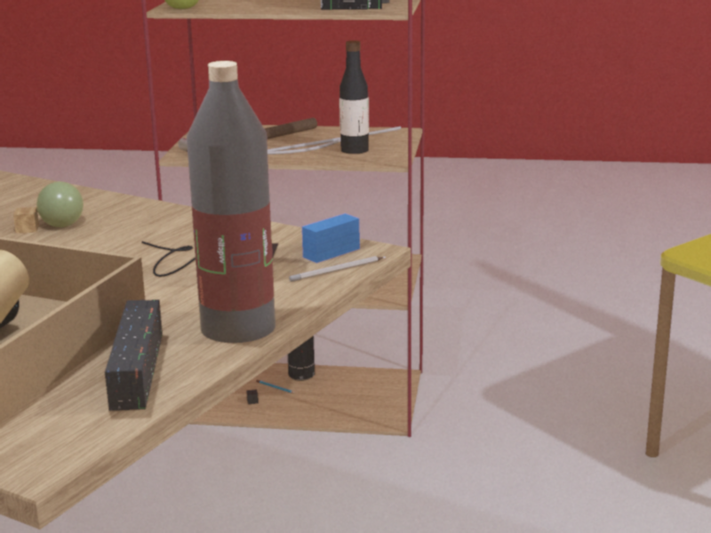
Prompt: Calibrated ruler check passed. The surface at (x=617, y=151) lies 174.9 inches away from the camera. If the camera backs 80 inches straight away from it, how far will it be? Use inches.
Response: 254.9

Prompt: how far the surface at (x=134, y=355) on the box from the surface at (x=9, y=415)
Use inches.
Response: 5.4

